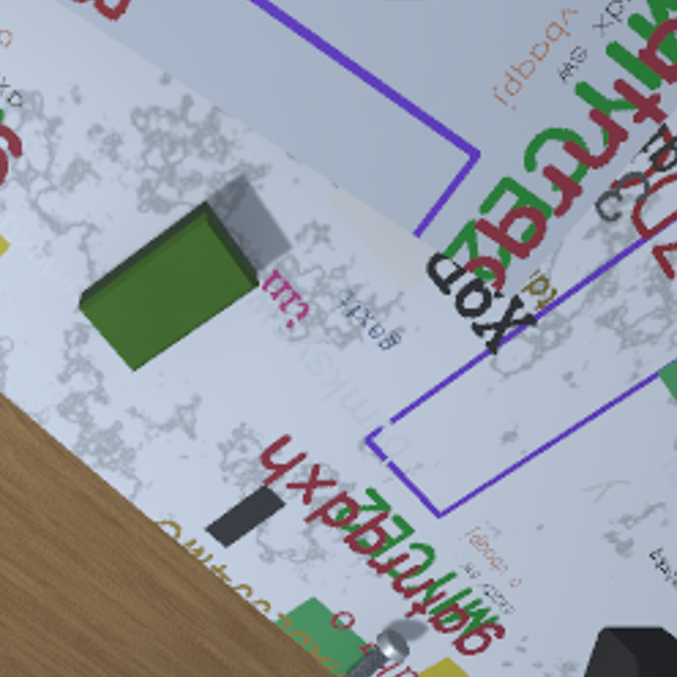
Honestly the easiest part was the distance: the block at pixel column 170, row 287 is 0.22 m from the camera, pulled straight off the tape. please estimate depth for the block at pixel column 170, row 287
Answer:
0.22 m
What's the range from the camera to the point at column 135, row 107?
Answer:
approximately 0.214 m
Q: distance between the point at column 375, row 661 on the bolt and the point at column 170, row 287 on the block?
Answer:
approximately 0.16 m
